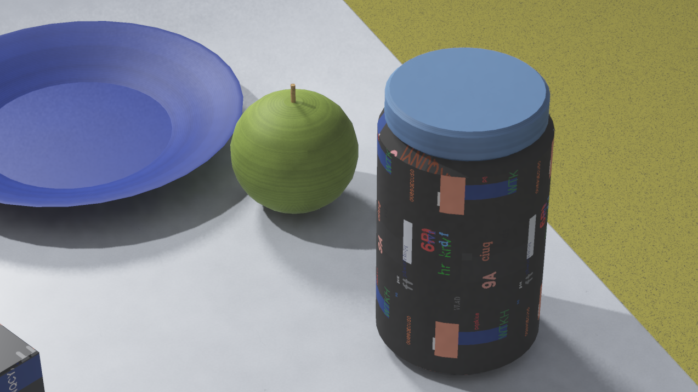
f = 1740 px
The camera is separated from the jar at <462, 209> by 73.9 cm.
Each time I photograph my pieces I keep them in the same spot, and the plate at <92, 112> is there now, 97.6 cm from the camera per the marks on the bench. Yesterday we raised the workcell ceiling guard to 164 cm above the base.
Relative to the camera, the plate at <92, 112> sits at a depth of 97.6 cm.
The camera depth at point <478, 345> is 78.6 cm.
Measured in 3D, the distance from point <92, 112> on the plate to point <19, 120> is 4.1 cm.
